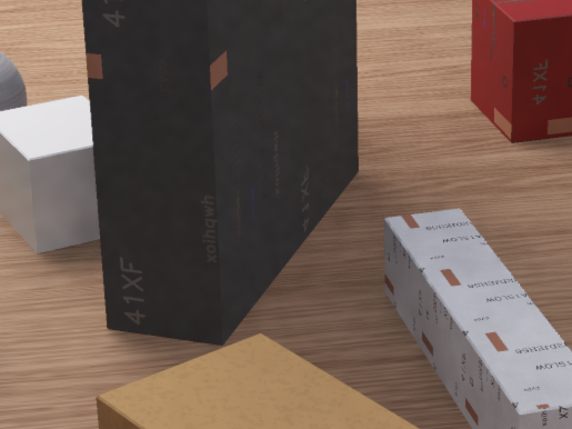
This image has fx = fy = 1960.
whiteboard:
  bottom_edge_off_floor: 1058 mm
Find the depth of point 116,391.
Roughly 750 mm.
